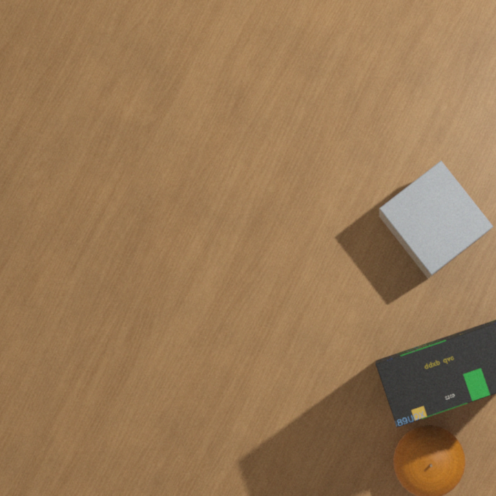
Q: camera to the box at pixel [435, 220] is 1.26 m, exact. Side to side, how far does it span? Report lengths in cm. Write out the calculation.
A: Depth: about 126.0 cm (your figure)
Edges: (402, 244), (467, 194)
Size in pixels = sqrt((467 - 402)^2 + (244 - 194)^2) = 82 px
Focal length: about 1220 px
Real size = depth * size in pixels / focal length = 126.0 * 82 / 1220 = 8.5 cm
